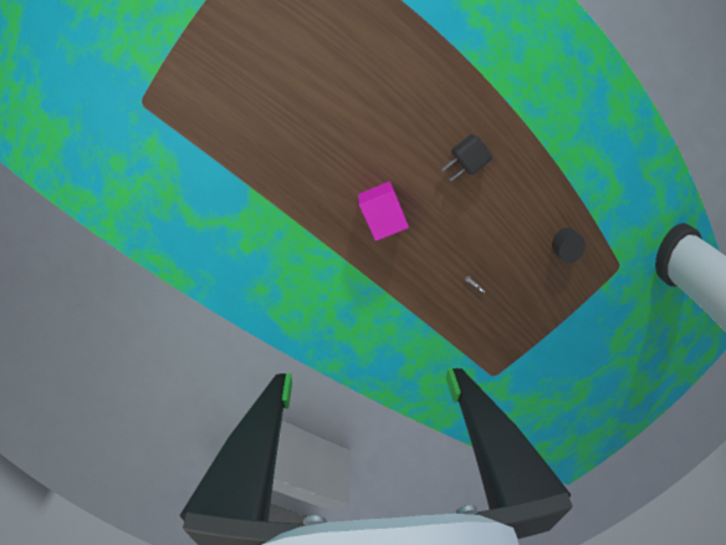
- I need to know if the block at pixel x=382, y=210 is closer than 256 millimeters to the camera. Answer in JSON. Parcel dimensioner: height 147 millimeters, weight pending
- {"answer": false}
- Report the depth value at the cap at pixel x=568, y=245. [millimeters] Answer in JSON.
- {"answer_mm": 353}
